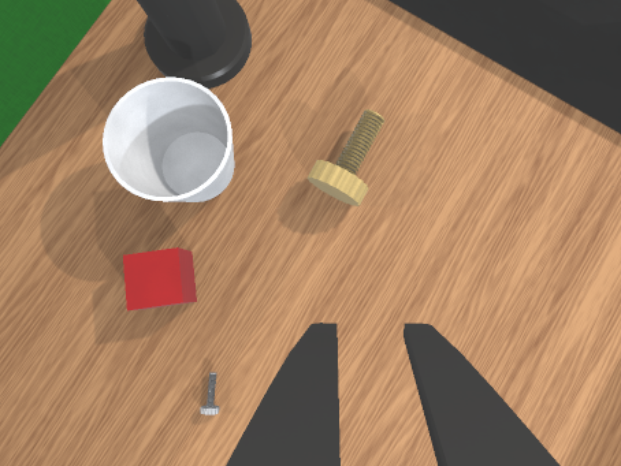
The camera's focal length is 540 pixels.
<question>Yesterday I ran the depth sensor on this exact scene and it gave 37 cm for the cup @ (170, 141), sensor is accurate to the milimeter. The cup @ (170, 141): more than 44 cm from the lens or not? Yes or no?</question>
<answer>No.</answer>
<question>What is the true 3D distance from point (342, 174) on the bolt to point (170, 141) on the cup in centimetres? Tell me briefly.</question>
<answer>Straight line: 12.3 cm.</answer>
